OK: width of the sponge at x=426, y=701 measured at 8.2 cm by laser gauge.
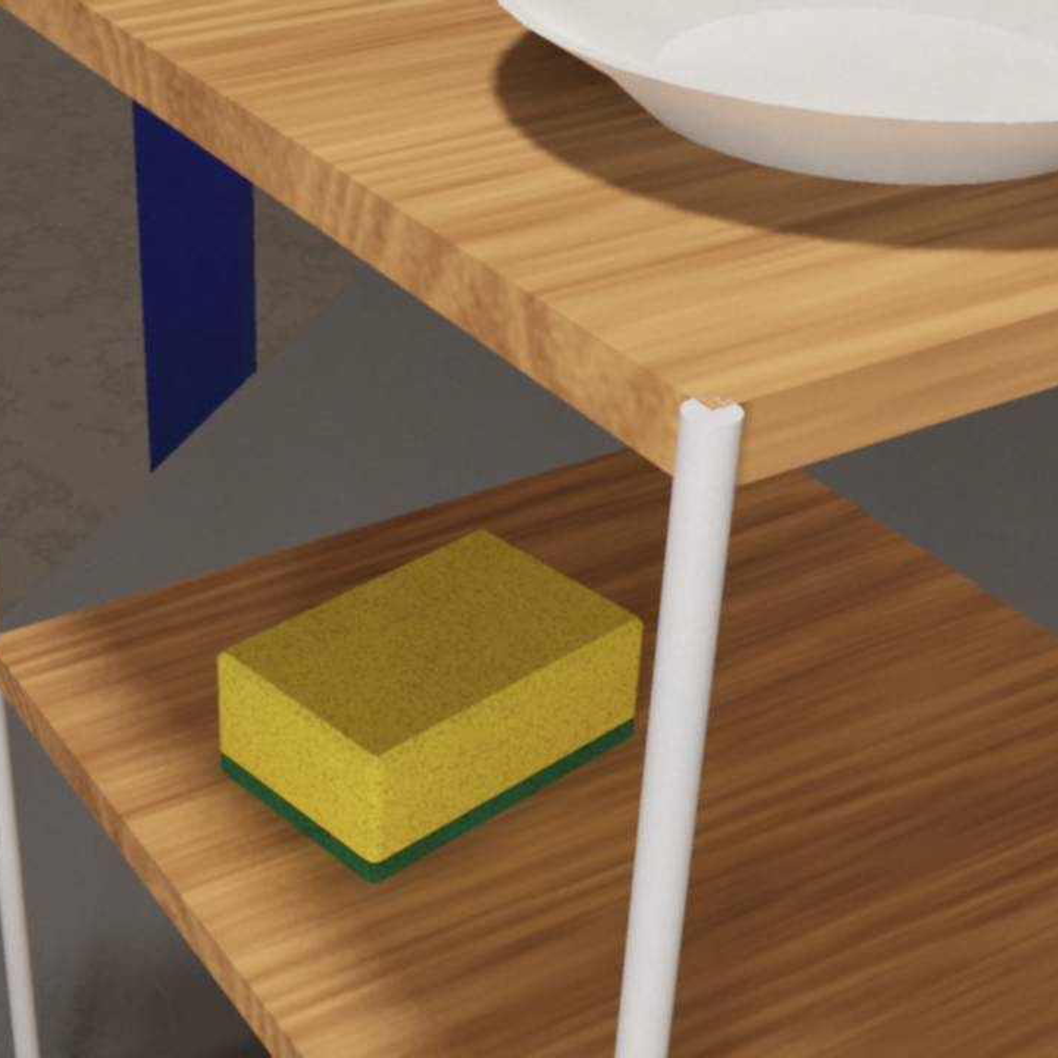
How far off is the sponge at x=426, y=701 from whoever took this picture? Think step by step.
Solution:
Real size ~ 8.2 cm (given)
Edge pixels: (367, 584), (499, 812)
Size in the image = sqrt((499 - 367)**2 + (812 - 584)**2) = 263 px
Focal length ~ 2090 px
Depth = focal length * real size / size in the image = 2090 * 8.2 / 263 = 65.2 cm
